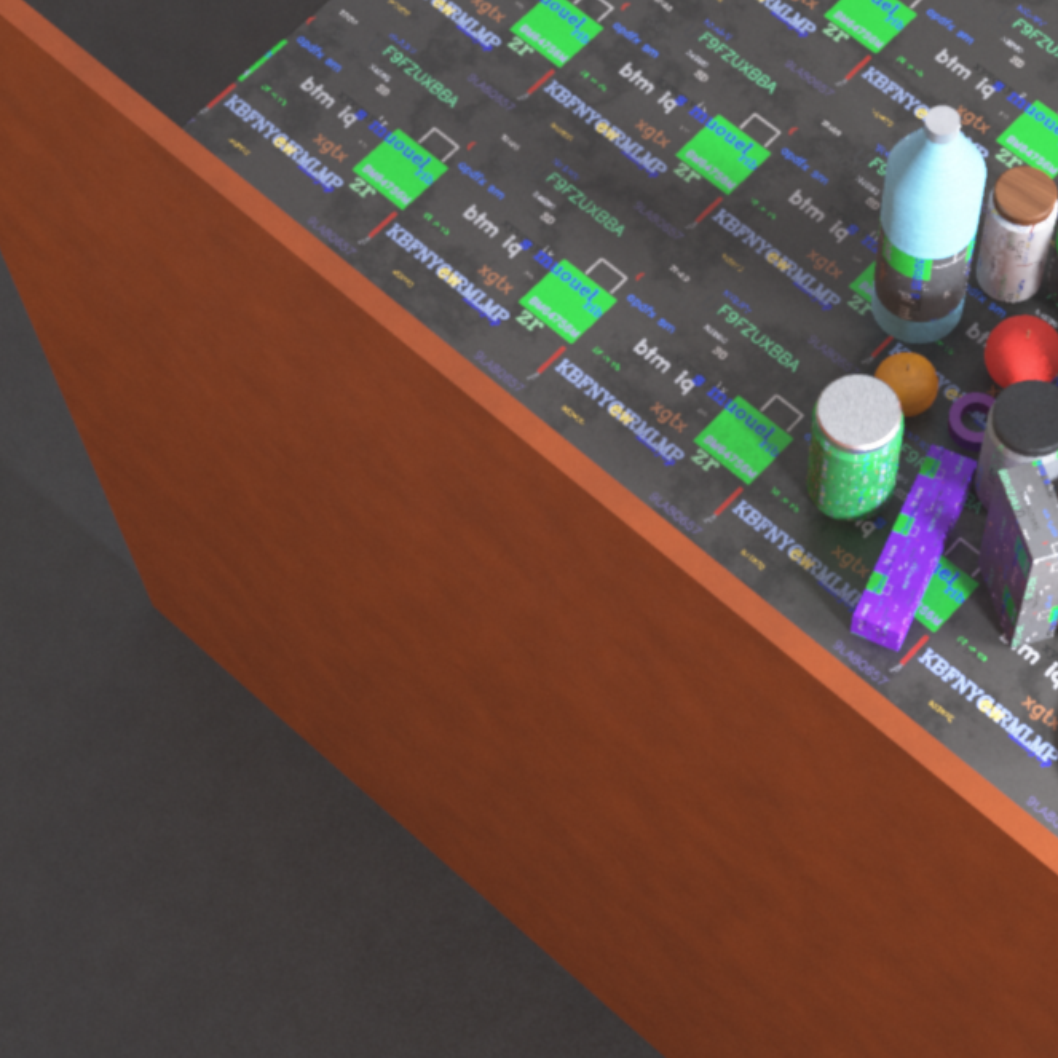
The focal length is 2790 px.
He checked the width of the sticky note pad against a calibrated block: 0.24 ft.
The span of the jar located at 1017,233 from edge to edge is 0.2 ft.
